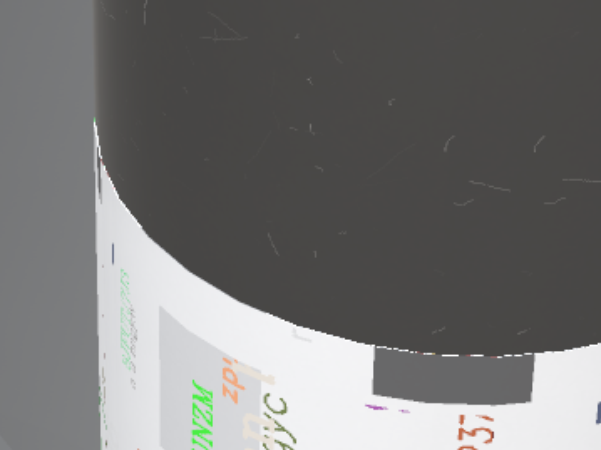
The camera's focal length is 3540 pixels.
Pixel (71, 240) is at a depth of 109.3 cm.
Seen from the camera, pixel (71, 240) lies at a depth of 109.3 cm.
